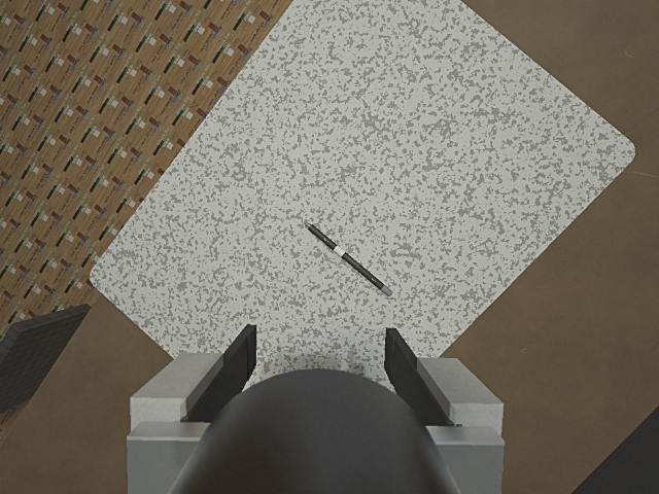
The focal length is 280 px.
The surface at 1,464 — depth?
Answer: around 35.8 cm
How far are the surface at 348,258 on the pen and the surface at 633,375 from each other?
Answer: around 31 cm
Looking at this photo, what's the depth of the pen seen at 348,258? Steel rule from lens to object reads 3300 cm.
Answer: That 3300 cm doesn't fit this picture. I'd estimate 28.9 cm.
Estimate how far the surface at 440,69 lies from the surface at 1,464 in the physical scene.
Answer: around 71.2 cm
